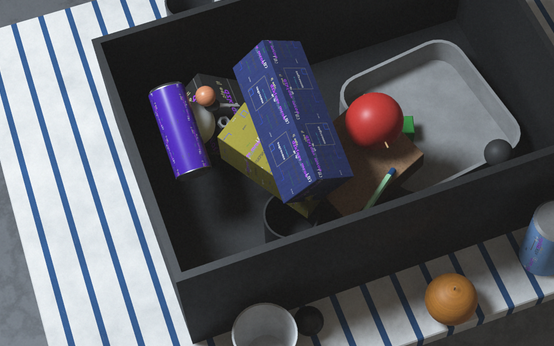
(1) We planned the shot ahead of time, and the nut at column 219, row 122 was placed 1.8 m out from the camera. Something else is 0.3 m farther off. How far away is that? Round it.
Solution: That would be 2.1 m.
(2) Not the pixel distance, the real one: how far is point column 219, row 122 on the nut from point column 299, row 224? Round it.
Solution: Straight line: 0.2 m.
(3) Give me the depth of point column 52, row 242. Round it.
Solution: The camera is 1.8 m from point column 52, row 242.
